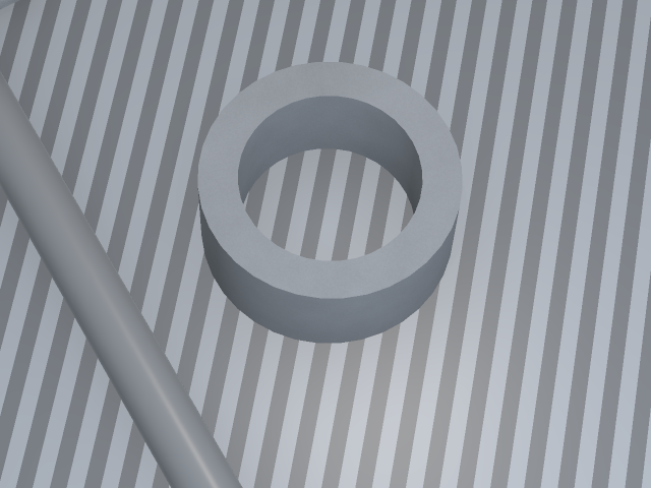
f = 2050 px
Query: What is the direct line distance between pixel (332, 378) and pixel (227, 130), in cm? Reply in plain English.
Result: My estimate is 11.2 cm.
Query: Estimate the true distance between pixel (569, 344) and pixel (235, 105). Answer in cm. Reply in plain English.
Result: My estimate is 17.3 cm.
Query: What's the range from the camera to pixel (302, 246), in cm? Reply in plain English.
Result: Approximately 88.1 cm.
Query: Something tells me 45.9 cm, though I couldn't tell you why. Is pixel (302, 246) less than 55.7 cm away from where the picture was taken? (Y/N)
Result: N
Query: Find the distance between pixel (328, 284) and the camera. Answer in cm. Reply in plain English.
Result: Roughly 82.1 cm.
